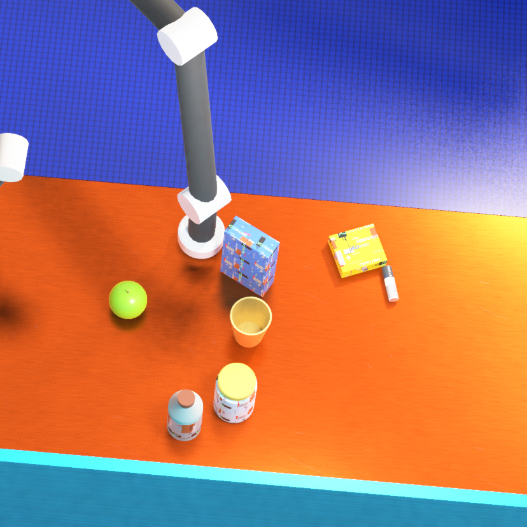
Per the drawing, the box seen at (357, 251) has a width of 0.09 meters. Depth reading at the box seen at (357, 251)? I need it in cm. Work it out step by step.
Actual span = 9.0 cm (given)
Opposite edges: (334, 257), (381, 244)
Span in pixels = √((381 − 334)² + (257 − 244)²) = 49 px
Focal length ≈ 2260 px
Depth = focal length × actual span ÷ span in pixels = 2260 × 9.0 ÷ 49 = 415.1 cm
